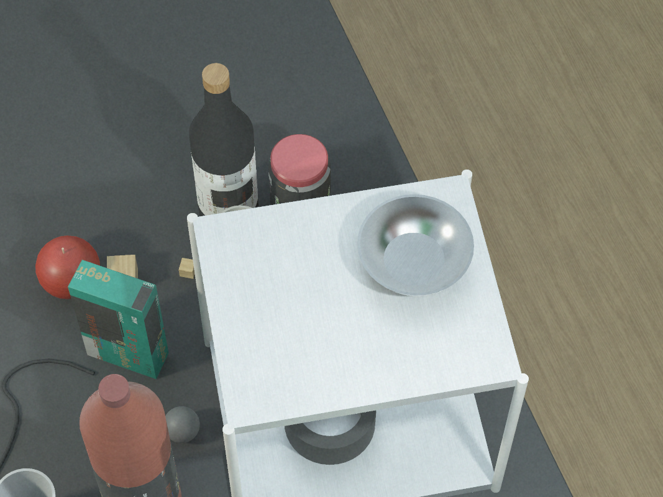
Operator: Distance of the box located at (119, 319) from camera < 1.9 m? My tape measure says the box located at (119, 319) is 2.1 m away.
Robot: No
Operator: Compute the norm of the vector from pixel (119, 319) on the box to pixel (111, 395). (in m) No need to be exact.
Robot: Roughly 0.3 m
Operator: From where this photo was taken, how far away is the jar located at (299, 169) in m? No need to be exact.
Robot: Roughly 2.3 m
